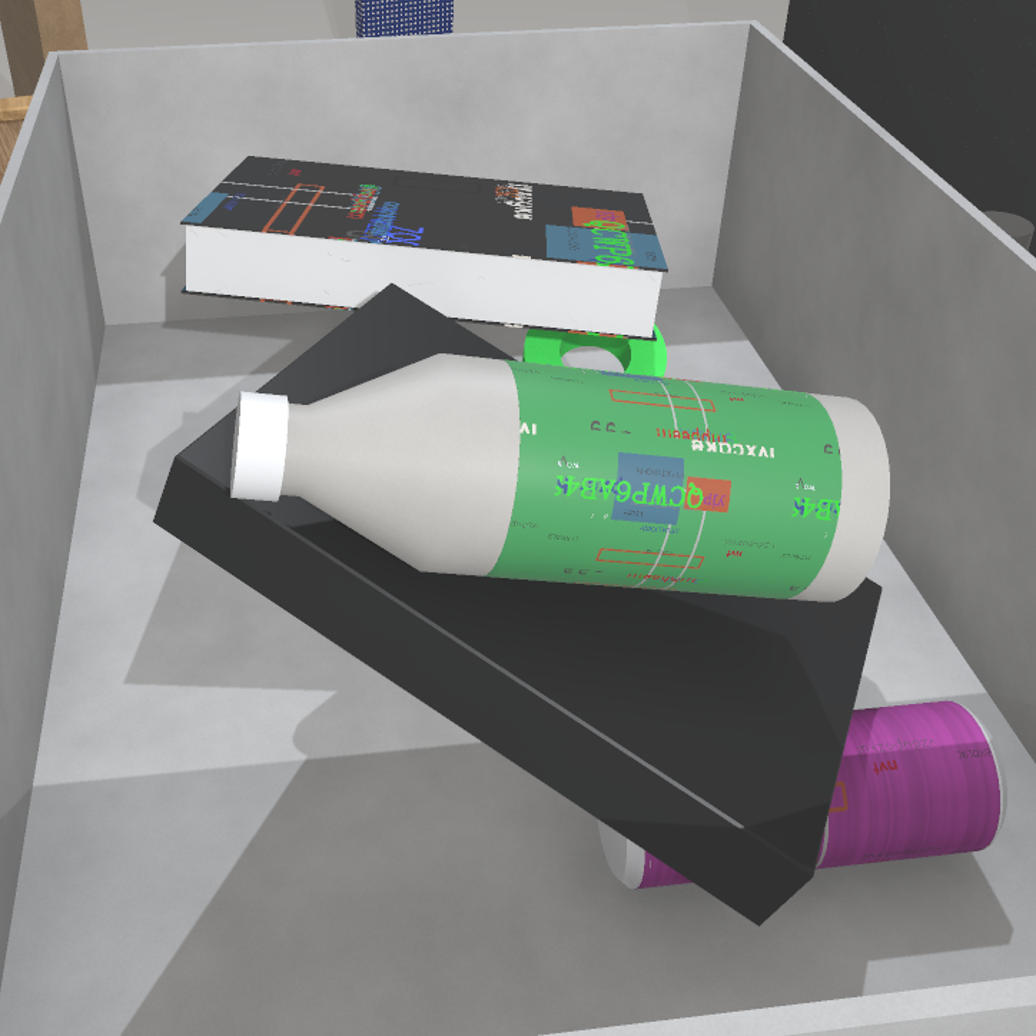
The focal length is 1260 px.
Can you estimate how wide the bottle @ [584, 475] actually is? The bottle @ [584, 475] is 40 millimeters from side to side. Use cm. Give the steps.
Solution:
Physical size ≈ 4.0 cm (your figure)
Answer: 4.0 cm
